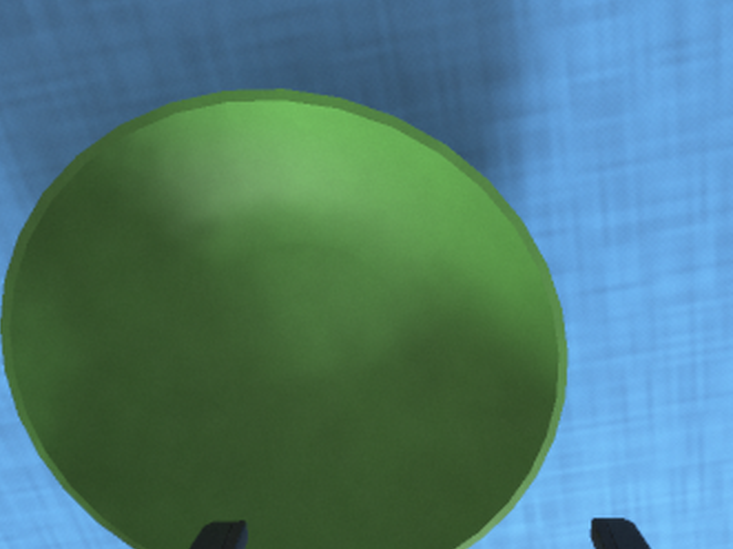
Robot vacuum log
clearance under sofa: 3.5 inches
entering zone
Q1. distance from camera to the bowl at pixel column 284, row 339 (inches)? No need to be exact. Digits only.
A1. 9

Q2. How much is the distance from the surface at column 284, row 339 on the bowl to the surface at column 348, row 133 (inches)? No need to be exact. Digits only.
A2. 3

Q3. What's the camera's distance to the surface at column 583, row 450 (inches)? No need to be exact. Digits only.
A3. 10

